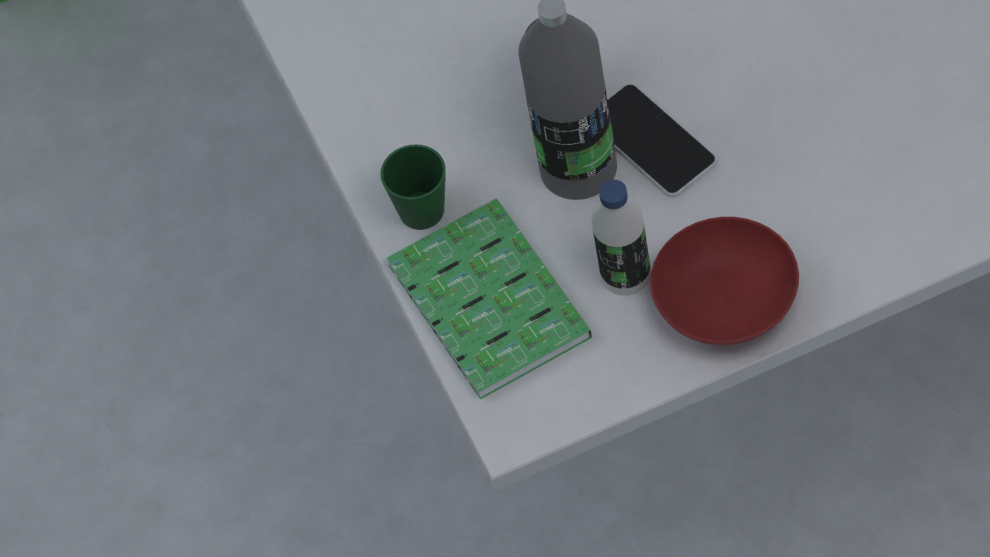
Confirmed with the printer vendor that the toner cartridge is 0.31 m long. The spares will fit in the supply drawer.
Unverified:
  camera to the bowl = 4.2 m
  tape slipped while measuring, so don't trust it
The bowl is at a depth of 4.95 m.
